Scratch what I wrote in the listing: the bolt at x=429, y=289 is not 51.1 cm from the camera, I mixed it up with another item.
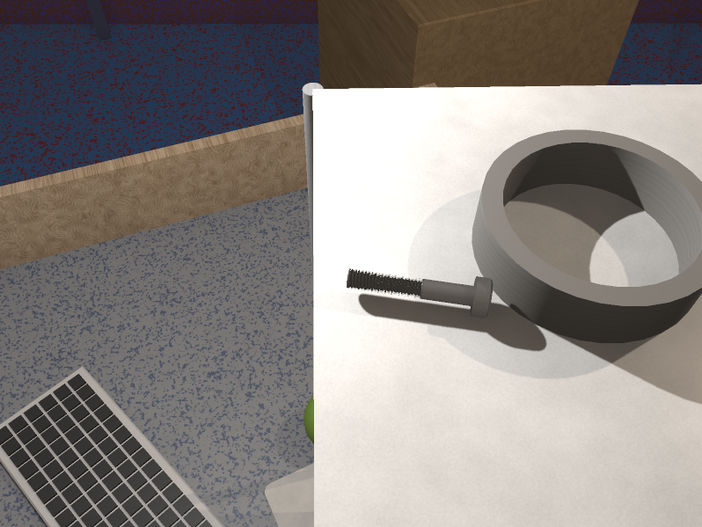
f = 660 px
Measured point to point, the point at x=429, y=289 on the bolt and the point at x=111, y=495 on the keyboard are 59 cm apart.
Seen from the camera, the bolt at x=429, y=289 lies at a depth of 24.7 cm.
